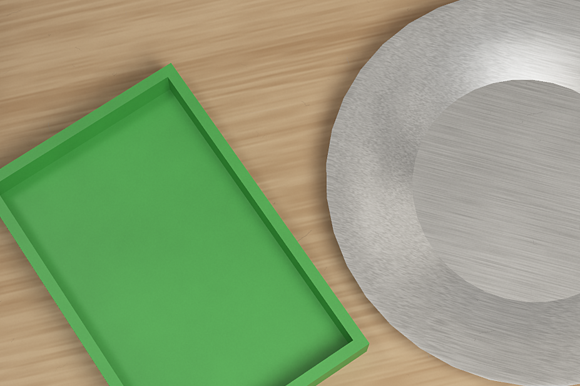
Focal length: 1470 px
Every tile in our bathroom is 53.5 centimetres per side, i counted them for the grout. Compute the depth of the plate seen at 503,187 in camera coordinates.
75.7 centimetres
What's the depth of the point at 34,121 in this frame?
76.7 centimetres
